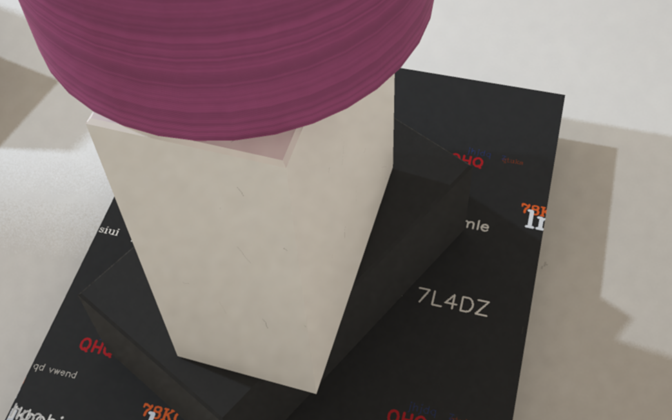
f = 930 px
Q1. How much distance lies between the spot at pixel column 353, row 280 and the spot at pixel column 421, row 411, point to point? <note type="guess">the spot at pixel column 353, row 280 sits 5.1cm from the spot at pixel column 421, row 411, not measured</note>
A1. 4.5cm

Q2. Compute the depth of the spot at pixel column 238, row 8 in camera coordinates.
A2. 13.1cm

